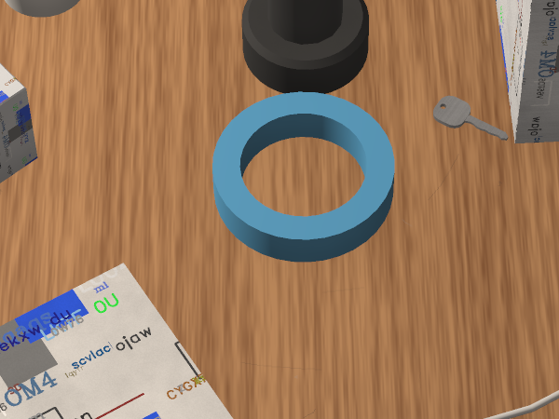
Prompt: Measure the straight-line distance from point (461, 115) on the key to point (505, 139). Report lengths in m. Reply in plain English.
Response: My estimate is 0.03m.

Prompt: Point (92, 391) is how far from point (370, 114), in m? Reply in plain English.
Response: It comes to 0.26m.

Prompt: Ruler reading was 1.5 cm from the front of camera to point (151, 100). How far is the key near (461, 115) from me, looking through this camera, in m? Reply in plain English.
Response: Somewhere near 1.45m.

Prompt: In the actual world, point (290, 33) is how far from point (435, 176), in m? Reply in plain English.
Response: Around 0.12m.

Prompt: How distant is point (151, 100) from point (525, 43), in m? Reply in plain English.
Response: About 0.25m.

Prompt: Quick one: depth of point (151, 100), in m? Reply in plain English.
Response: I think there's been a mix-up: it looks like 1.46m, not 1.5 cm.

